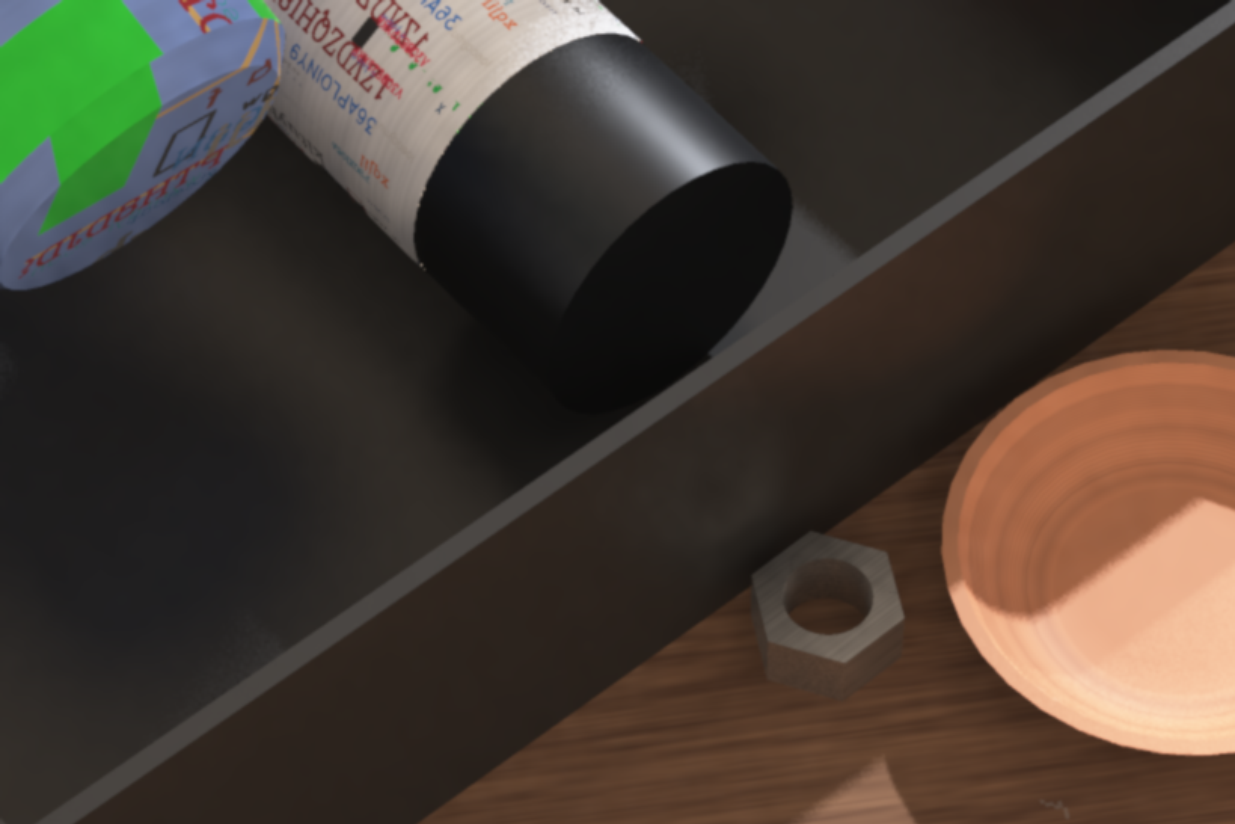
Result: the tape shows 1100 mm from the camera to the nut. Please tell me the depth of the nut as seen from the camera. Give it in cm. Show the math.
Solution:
Distance ≈ 110.0 cm (your figure)
There's nothing to calculate: the depth is 110.0 cm.
